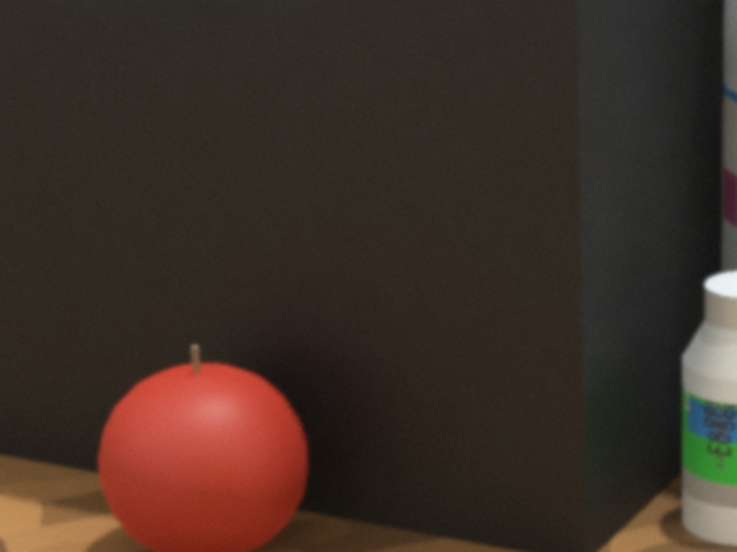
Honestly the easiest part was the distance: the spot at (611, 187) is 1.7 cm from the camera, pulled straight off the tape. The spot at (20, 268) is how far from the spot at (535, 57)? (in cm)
~25.2 cm

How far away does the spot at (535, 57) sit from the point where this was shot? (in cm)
~76.3 cm

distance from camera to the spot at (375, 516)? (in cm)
~85.4 cm

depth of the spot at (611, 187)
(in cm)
1.7 cm can't be right. It looks like about 79.3 cm.

